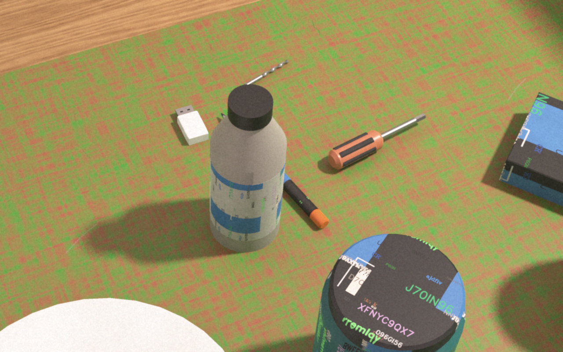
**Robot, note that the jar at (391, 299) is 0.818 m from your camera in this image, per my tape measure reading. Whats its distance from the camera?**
0.818 m.

